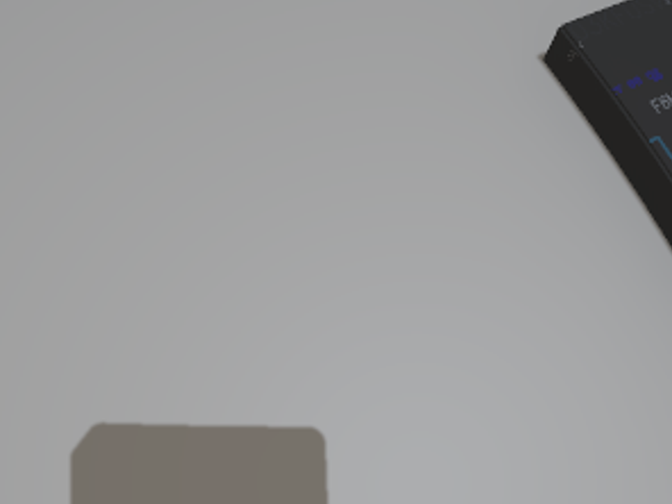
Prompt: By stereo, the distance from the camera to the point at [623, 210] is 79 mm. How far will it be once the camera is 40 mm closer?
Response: 39 mm

